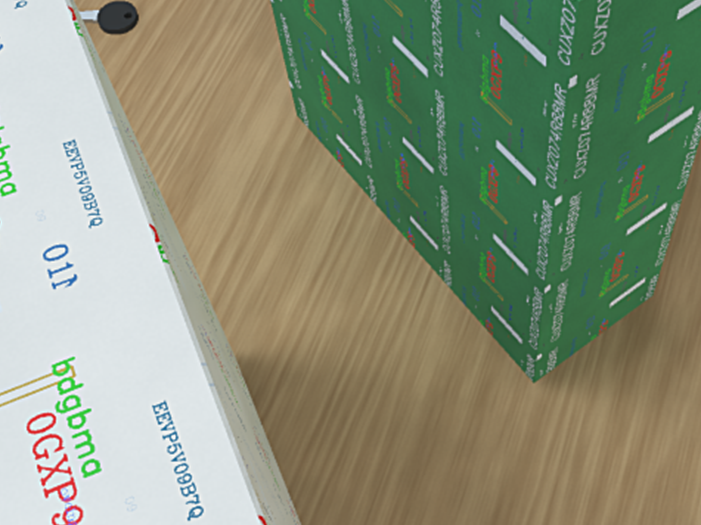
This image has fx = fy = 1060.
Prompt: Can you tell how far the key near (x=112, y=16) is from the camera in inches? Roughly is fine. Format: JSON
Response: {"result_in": 20}

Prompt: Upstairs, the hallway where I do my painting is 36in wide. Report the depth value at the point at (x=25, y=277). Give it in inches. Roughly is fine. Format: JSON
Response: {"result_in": 8}

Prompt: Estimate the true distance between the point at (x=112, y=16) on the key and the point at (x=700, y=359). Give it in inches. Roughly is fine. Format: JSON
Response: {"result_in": 12}

